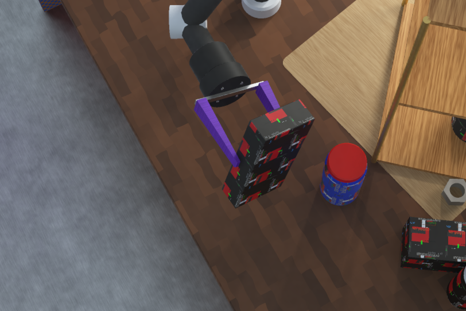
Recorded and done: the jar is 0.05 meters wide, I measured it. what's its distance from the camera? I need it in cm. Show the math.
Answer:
True span = 5.0 cm (your figure)
Edge pixels: (323, 169), (363, 179)
Span in the image = sqrt((363 - 323)**2 + (179 - 169)**2) = 41 px
Focal length ~ 910 px
Distance from the camera = focal length * true span / span in the image = 910 * 5.0 / 41 = 111.0 cm
